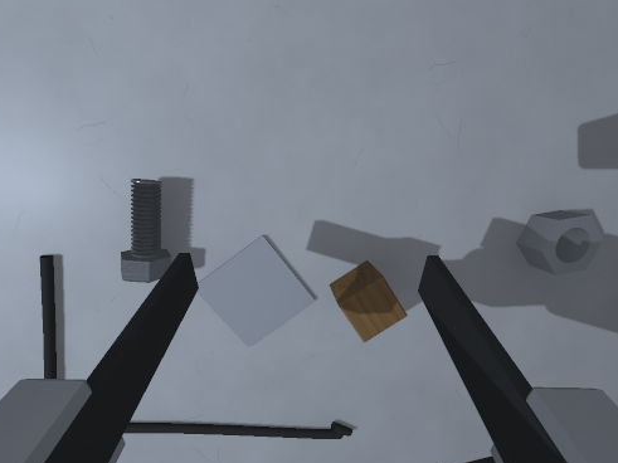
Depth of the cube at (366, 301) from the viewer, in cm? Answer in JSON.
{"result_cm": 16.4}
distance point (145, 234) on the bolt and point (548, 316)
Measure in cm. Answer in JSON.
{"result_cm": 29.8}
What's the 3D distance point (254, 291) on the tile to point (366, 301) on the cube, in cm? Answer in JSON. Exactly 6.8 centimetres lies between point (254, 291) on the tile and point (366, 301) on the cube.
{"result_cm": 6.8}
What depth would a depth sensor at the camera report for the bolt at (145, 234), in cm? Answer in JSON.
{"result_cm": 14.1}
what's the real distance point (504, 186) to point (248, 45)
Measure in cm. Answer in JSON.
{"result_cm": 17.3}
